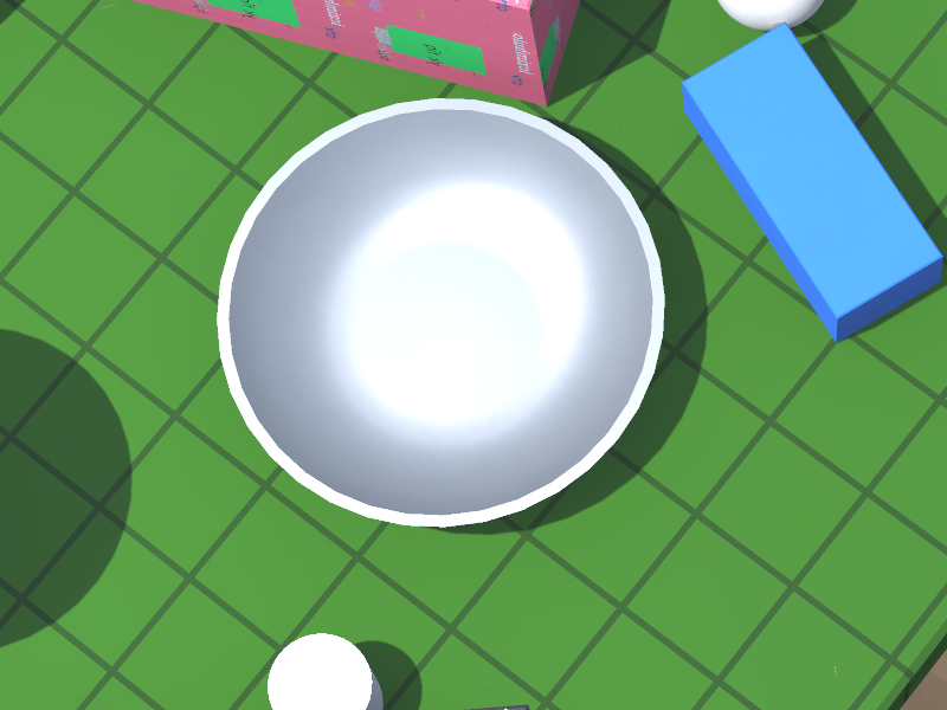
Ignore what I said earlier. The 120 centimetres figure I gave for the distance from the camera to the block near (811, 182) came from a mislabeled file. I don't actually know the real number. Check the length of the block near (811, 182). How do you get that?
Depth ≈ 90.7 cm
Opposite edges: (729, 55), (894, 307)
Size in the image = √((894 − 729)² + (307 − 55)²) = 301 px
Focal length ≈ 3560 px
Physical size = depth × size in the image ÷ focal length = 90.7 × 301 ÷ 3560 = 7.7 cm
